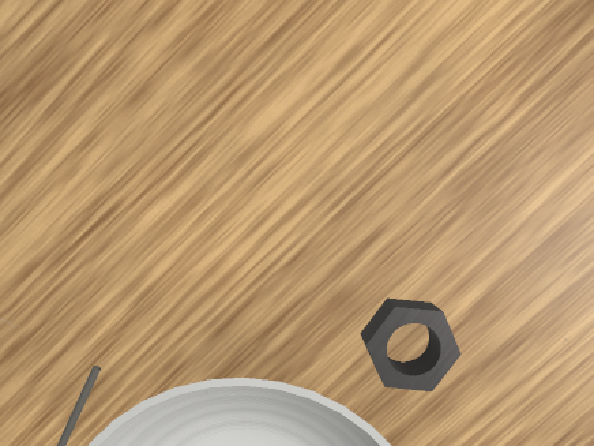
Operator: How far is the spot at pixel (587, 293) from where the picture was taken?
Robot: approximately 220 mm
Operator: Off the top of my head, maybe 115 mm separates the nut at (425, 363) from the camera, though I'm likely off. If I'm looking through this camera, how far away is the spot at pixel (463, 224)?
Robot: approximately 217 mm
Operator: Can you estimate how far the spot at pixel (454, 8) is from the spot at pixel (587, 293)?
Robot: approximately 127 mm
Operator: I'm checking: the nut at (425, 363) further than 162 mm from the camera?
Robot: yep
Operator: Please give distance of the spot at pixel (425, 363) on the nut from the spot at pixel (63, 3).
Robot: approximately 200 mm
